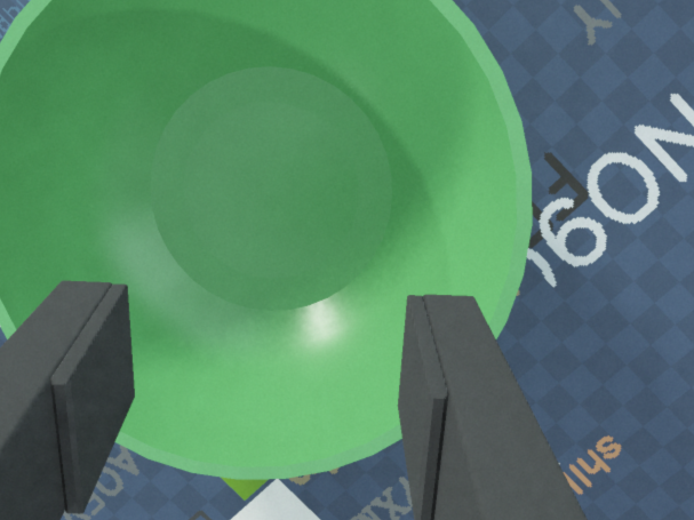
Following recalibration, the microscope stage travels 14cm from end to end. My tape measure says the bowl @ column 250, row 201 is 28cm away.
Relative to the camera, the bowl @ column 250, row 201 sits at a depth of 28cm.
